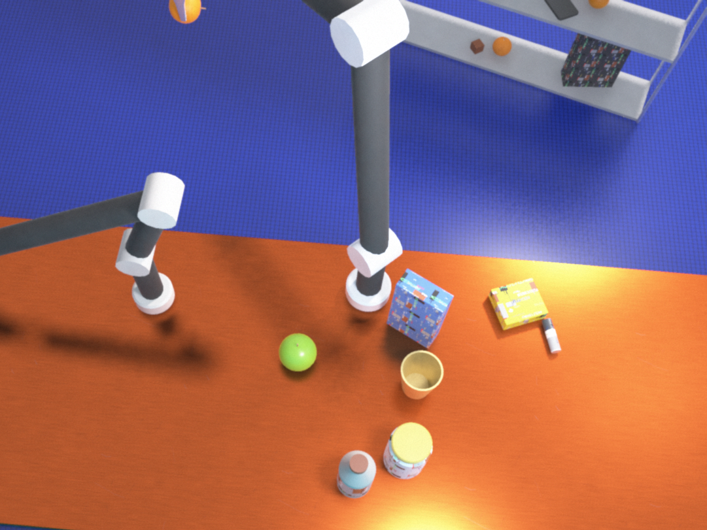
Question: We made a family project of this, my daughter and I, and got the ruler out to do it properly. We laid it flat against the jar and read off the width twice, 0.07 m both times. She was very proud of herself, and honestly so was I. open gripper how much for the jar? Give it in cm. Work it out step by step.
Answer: Actual size ≈ 7.0 cm, as given
No estimate is needed, so the answer is 7.0 cm.
